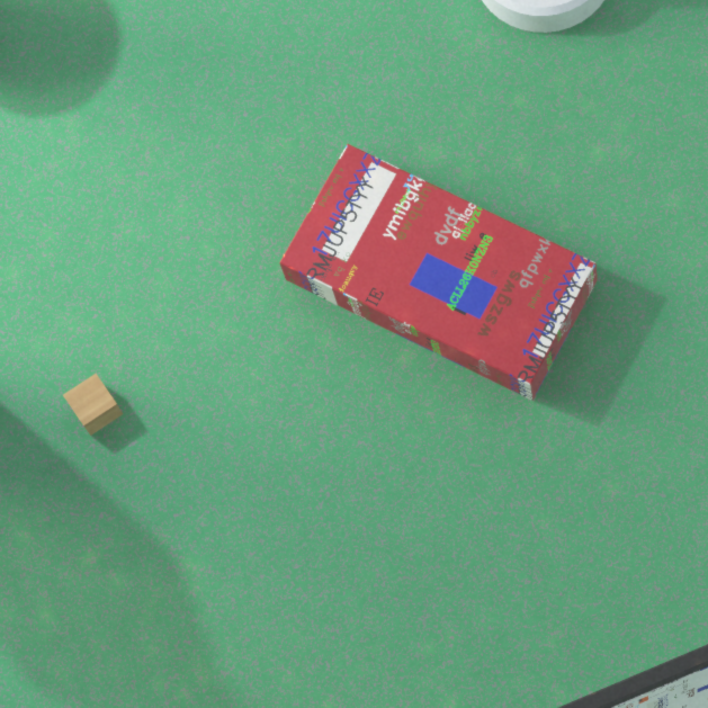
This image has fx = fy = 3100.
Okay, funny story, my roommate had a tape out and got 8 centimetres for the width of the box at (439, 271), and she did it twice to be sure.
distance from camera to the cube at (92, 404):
163 centimetres
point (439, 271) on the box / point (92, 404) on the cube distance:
19 centimetres
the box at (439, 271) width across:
8 centimetres
